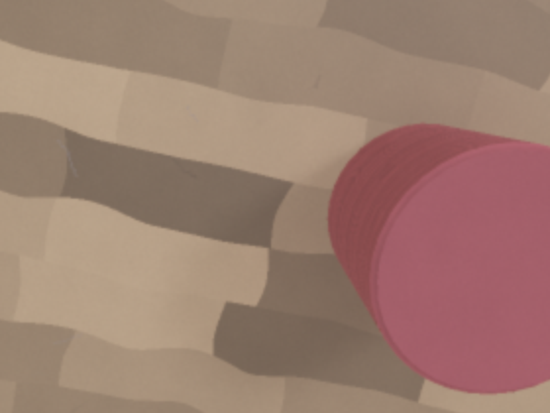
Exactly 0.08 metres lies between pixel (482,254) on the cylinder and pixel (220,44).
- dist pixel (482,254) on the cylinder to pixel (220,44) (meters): 0.08
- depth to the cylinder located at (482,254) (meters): 0.12
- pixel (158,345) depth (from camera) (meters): 0.17
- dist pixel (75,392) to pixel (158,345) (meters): 0.03
